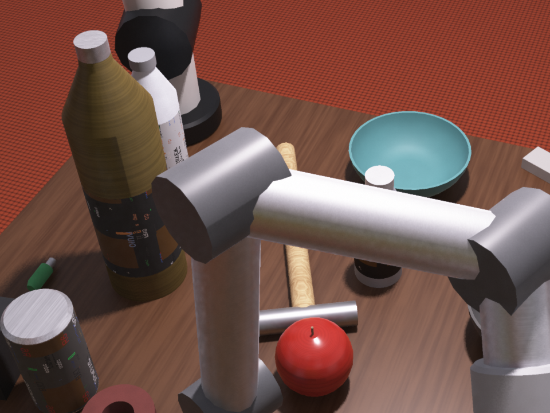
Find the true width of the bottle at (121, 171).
~8.6 centimetres

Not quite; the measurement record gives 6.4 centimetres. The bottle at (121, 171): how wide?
6.4 centimetres

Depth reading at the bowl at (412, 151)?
~84.9 centimetres

